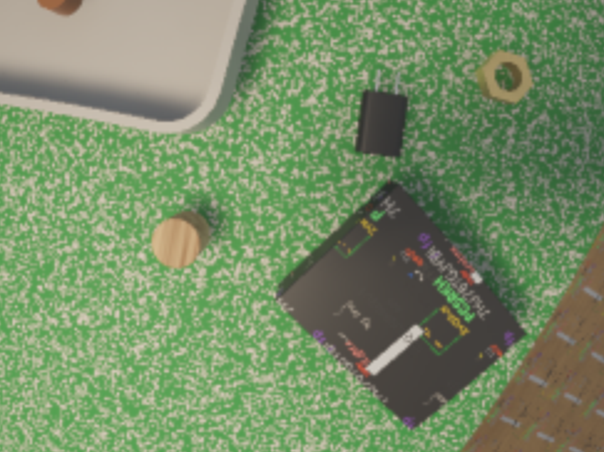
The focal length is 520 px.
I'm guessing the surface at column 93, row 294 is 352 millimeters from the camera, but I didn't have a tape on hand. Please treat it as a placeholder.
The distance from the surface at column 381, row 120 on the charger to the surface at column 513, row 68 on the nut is 100 millimeters.
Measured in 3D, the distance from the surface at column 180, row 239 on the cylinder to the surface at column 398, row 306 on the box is 143 millimeters.
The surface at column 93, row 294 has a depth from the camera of 362 millimeters.
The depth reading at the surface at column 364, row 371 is 327 millimeters.
